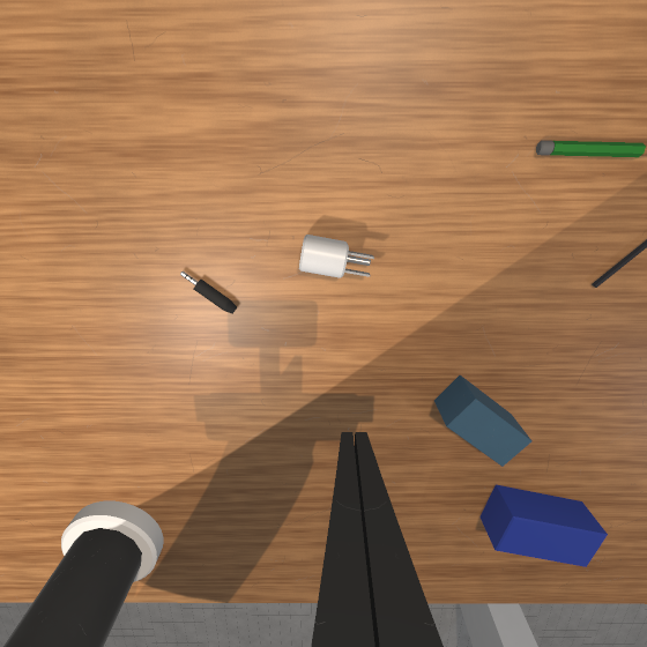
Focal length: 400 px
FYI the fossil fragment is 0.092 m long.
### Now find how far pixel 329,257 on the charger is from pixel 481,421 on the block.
Straight line: 0.169 m.

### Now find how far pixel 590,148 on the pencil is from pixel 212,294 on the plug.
They're about 0.277 m apart.

